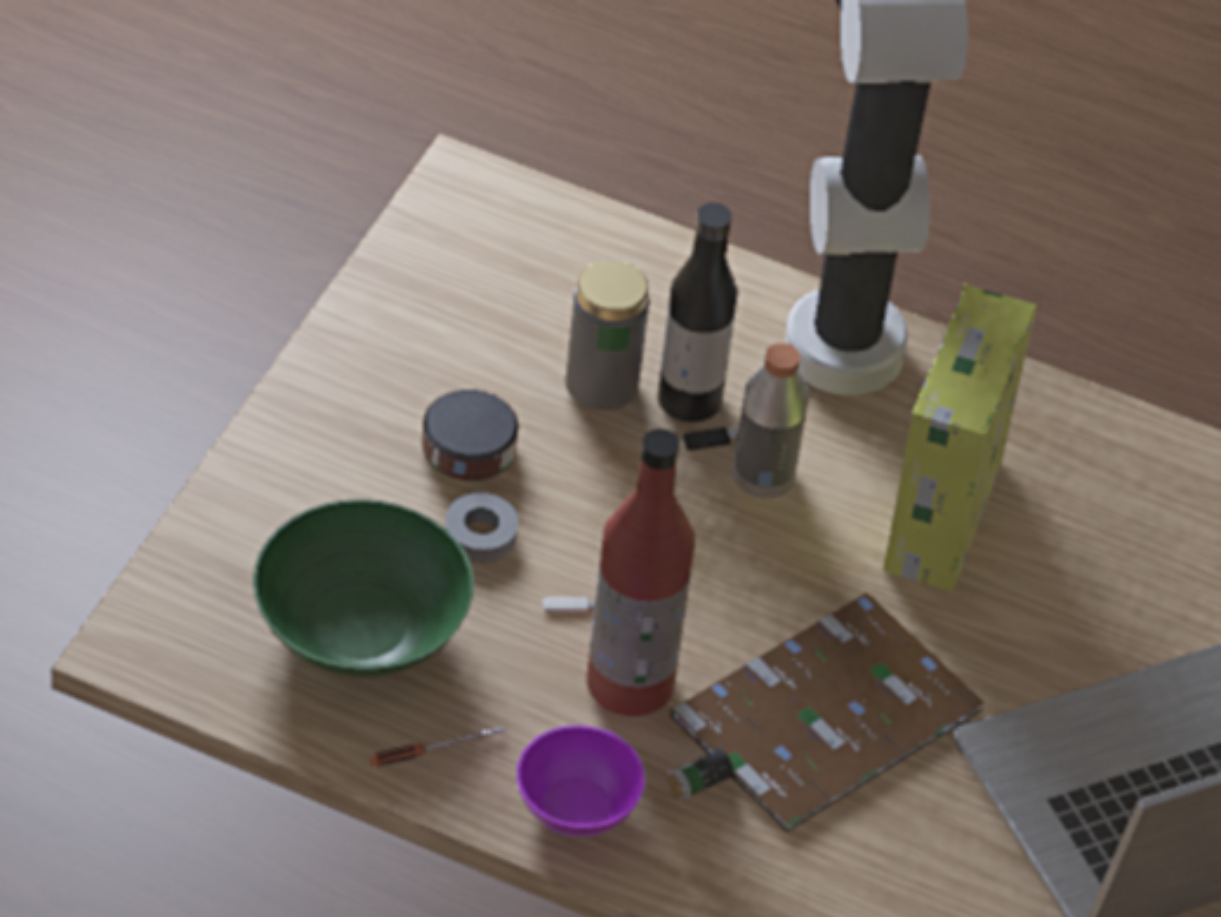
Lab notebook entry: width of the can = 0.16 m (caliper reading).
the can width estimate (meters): 0.16
